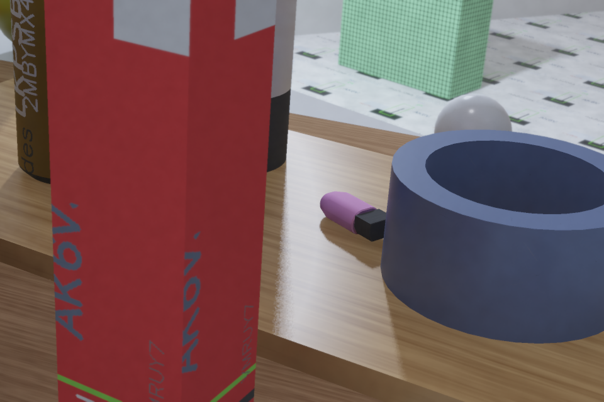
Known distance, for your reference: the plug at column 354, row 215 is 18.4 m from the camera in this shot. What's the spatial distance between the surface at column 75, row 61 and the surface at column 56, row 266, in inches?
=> about 2.4 inches
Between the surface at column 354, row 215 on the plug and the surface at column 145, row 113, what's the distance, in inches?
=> about 8.8 inches
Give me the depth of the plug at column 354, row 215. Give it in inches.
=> Roughly 18.4 inches. The 18.4 m figure must have the wrong number or unit.
